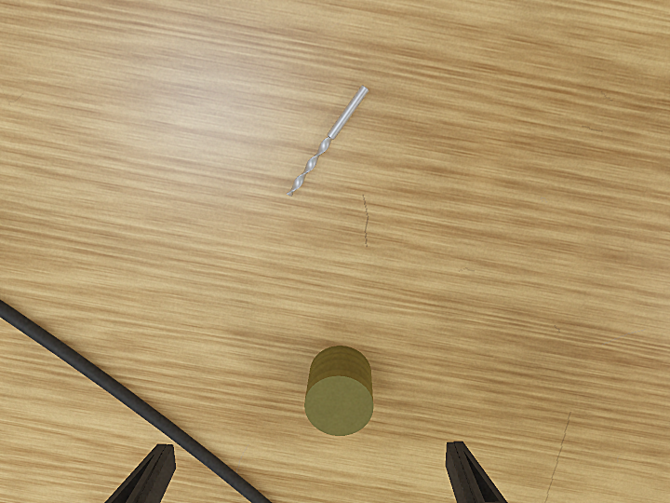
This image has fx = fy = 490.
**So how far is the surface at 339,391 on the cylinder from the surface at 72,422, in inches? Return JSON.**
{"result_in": 5.4}

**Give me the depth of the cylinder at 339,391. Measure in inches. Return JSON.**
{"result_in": 7.7}

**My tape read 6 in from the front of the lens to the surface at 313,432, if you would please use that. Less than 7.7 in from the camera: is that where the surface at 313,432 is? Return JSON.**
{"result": true}

